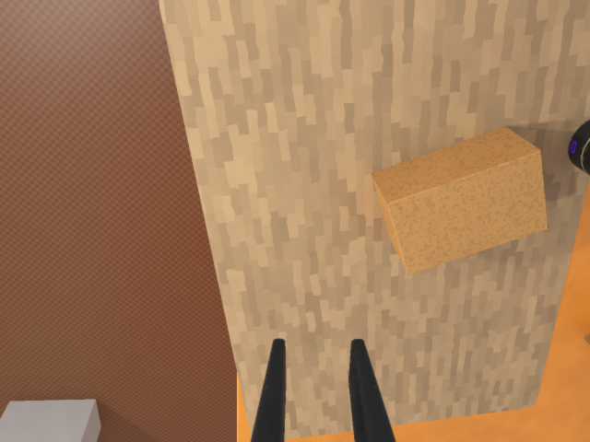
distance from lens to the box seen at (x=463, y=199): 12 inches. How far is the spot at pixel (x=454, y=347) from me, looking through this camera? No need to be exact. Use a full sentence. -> The camera sees the spot at pixel (x=454, y=347) at a depth of 17 inches.
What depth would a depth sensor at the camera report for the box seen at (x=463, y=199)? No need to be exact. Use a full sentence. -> Seen from the camera, the box seen at (x=463, y=199) lies at a depth of 12 inches.
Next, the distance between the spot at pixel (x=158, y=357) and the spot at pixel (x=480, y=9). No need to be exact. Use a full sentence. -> The Euclidean distance from the spot at pixel (x=158, y=357) to the spot at pixel (x=480, y=9) measures 45 inches.
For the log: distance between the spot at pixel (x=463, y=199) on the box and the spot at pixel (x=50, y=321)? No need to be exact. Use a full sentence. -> Going straight from the spot at pixel (x=463, y=199) on the box to the spot at pixel (x=50, y=321) covers 43 inches.
